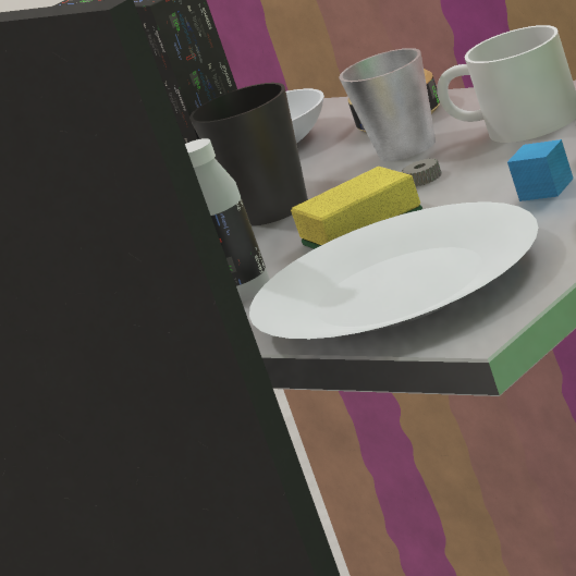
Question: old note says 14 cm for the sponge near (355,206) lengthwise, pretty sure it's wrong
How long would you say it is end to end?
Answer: 10 cm.

